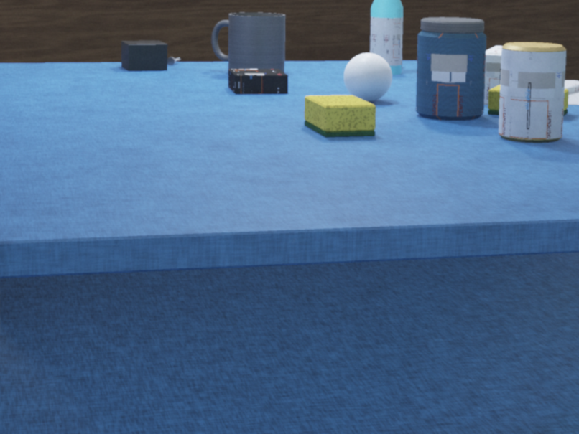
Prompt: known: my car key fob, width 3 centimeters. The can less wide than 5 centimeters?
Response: no

